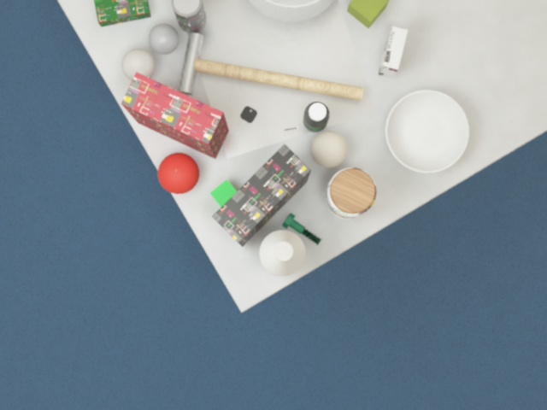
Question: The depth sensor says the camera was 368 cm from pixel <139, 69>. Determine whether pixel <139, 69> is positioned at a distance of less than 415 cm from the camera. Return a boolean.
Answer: true

